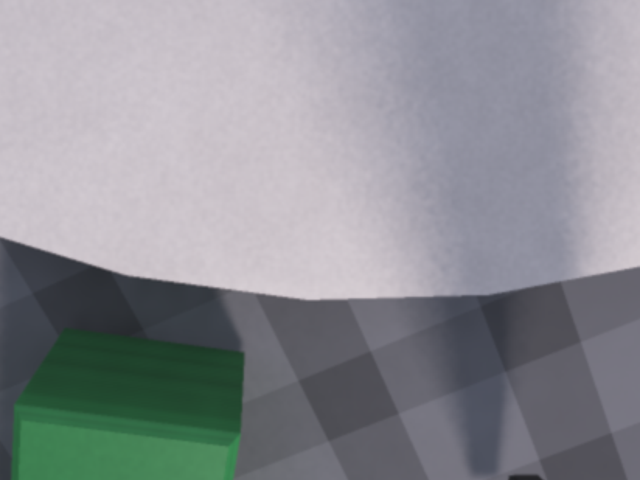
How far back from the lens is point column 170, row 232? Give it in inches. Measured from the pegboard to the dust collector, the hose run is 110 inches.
about 3.2 inches
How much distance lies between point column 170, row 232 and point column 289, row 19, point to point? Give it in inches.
about 1.2 inches
